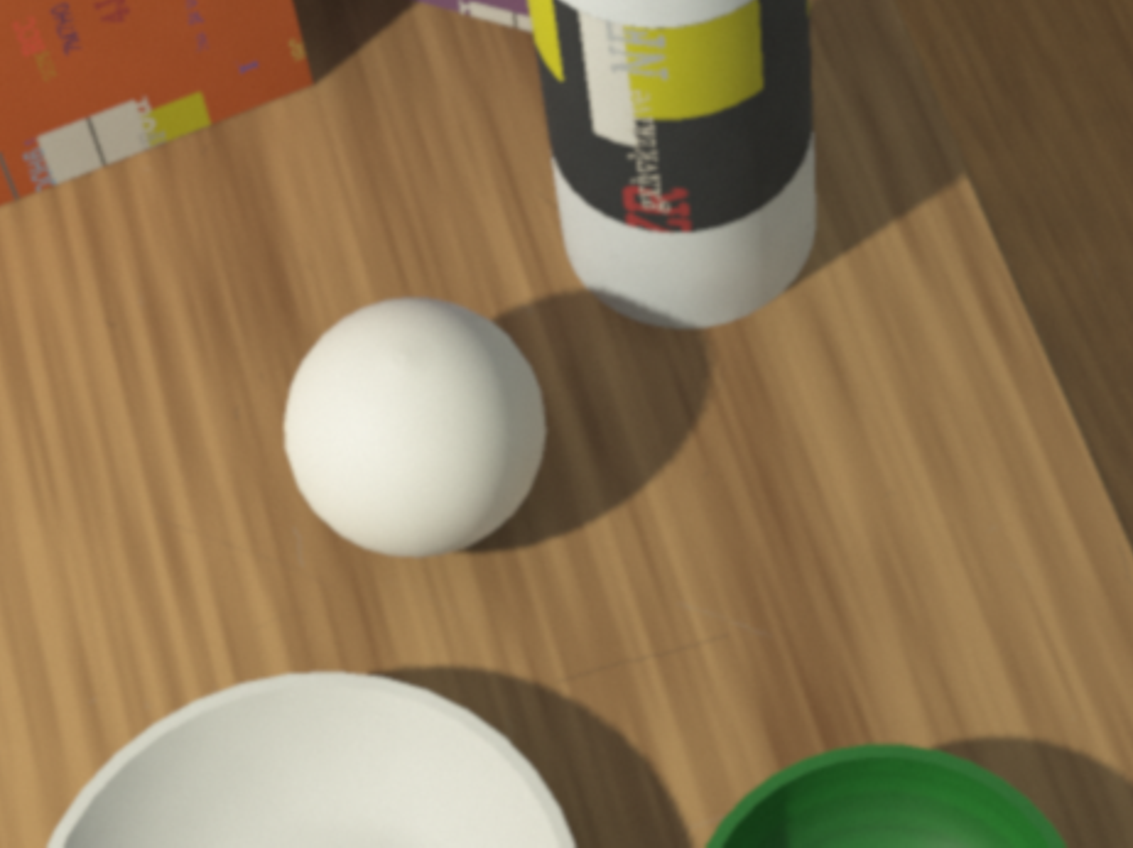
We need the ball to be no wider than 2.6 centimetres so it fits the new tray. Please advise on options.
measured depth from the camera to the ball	66.7 centimetres
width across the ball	5.5 centimetres
